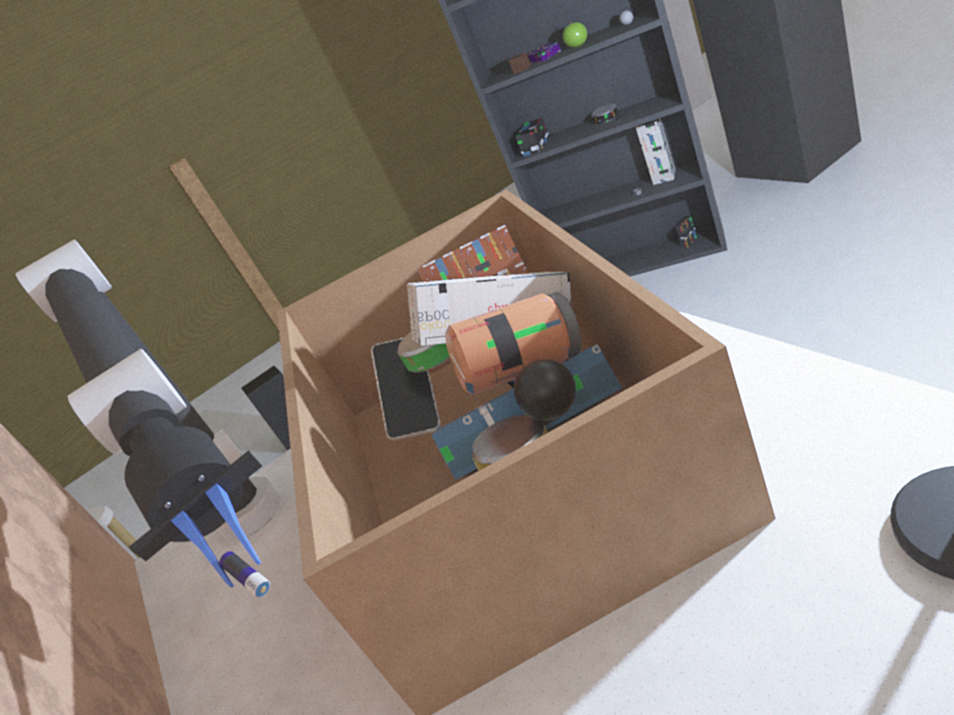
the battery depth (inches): 22.2
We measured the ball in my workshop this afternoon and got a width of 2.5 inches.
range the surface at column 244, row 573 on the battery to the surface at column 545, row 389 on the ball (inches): 13.2
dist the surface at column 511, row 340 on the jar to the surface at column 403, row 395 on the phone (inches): 10.3
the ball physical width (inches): 2.5
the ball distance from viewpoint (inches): 29.1
